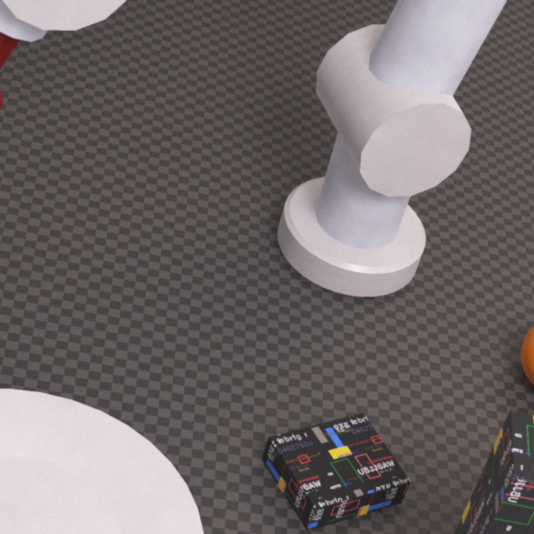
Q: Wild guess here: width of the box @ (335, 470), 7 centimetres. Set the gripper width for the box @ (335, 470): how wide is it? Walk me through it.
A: Depth ≈ 127.5 cm
Edge pixels: (279, 486), (390, 453)
Apparent span = √((390 - 279)² + (486 - 453)²) = 116 px
Focal length ≈ 1680 px
Physical span = depth × apparent span / focal length = 127.5 × 116 / 1680 = 8.8 cm
